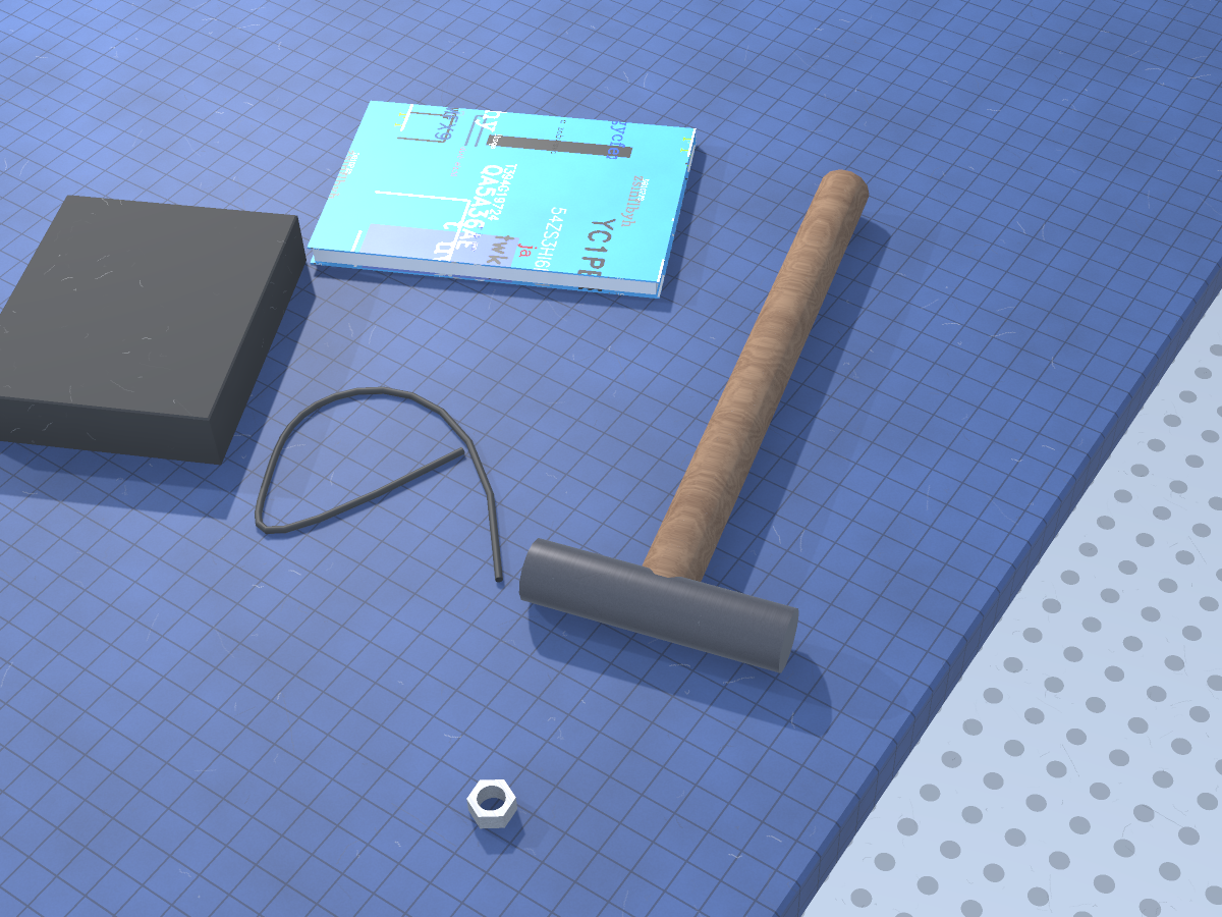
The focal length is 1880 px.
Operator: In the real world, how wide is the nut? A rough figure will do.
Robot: About 2 cm across.
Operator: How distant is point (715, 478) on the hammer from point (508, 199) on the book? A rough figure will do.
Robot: Roughly 22 cm.
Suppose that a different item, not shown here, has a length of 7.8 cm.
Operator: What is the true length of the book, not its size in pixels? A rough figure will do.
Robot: I make the book about 17 cm.
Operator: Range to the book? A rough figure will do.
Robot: Around 93 cm.
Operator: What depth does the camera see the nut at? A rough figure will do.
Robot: Its depth is about 71 cm.
